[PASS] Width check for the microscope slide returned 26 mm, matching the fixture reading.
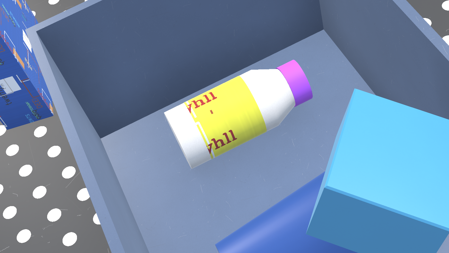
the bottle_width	42 mm
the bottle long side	97 mm
